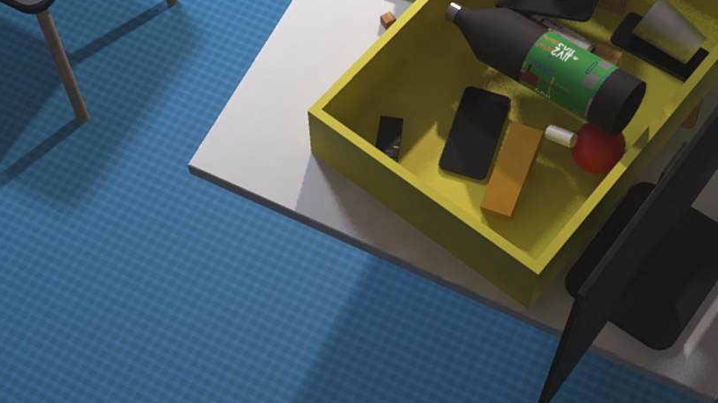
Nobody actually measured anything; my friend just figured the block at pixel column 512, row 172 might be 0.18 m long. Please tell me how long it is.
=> 0.14 m
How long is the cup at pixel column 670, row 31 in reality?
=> 0.09 m
